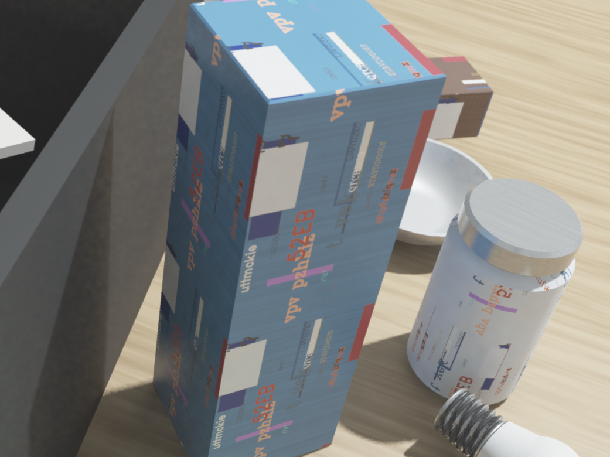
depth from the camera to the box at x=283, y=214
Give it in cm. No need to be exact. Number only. 32
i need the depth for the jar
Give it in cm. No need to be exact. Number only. 42
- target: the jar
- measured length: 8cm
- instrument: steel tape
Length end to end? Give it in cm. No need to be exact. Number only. 8
